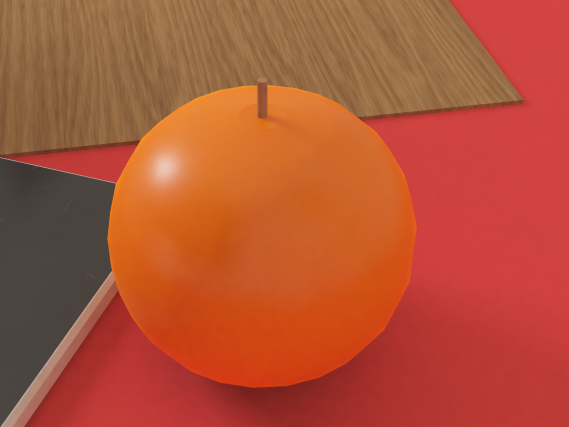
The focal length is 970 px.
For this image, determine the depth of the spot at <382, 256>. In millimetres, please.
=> 235 millimetres
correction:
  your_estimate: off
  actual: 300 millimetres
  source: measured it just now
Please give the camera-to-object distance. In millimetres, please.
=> 300 millimetres
